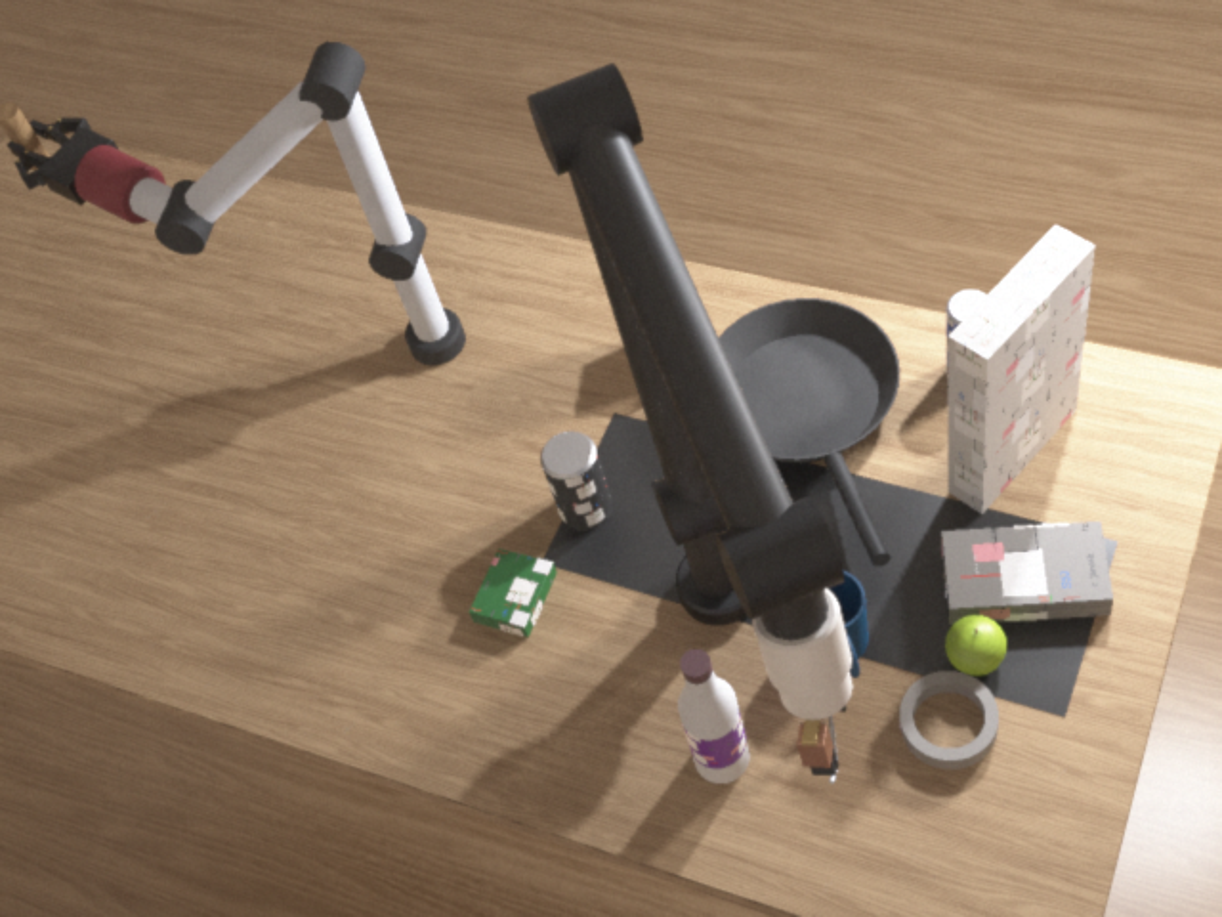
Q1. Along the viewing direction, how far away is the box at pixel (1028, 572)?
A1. 184 centimeters

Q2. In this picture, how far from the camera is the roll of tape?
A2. 180 centimeters

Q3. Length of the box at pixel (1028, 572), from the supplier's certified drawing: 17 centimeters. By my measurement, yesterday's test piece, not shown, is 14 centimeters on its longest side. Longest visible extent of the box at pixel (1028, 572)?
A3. 17 centimeters

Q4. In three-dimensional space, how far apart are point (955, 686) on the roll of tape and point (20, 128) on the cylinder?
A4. 122 centimeters

